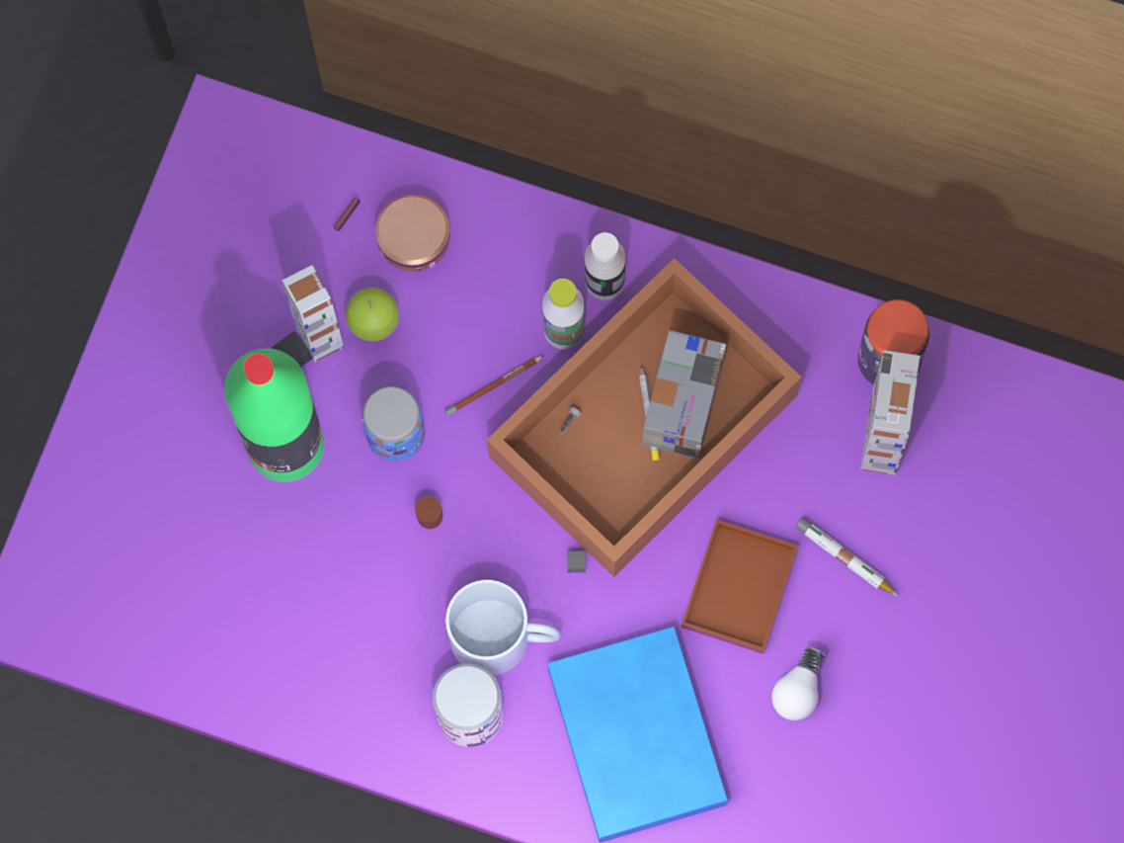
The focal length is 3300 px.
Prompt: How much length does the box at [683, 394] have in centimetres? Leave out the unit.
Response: 13

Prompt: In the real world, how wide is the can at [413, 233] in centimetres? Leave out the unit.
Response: 9

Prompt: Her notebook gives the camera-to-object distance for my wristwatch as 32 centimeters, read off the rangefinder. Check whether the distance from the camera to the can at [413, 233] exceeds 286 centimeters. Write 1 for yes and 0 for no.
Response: 1

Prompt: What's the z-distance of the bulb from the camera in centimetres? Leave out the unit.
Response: 364

